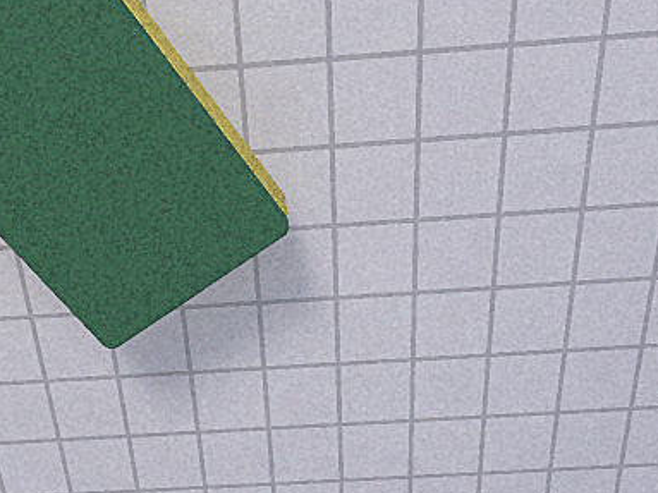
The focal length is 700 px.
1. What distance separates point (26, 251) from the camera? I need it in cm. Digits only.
20.1
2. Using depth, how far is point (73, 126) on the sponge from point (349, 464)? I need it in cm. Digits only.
17
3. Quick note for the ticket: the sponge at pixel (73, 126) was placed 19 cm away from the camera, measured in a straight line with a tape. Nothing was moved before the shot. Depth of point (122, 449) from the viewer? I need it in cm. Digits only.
26.9
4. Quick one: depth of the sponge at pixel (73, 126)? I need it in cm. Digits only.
19
